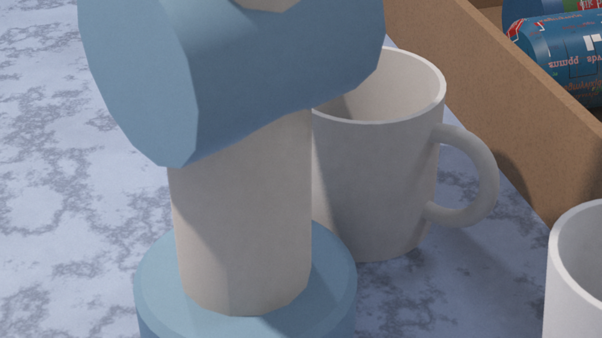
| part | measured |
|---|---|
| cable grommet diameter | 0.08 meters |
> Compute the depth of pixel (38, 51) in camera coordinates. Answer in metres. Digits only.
0.637
